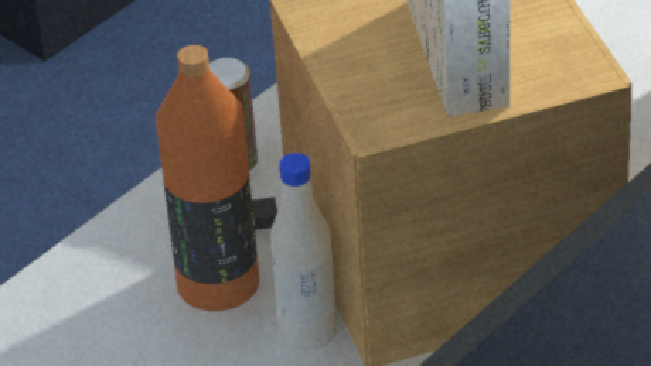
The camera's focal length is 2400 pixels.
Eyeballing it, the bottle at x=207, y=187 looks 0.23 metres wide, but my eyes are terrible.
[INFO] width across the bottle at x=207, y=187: 0.09 metres
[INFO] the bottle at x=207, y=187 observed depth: 2.39 metres
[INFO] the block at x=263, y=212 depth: 2.59 metres
